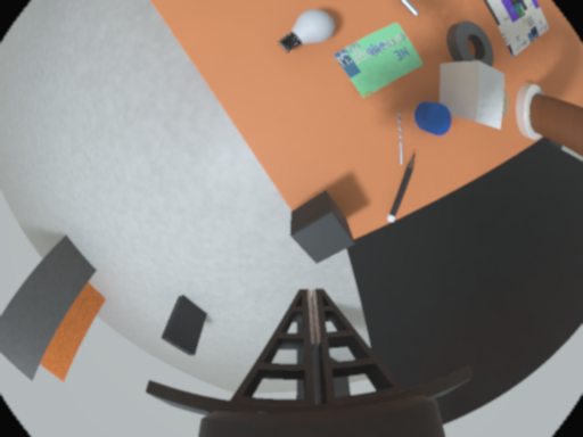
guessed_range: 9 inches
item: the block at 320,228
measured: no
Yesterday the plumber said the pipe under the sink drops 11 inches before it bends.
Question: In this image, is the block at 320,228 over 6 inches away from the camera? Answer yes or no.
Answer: Yes.

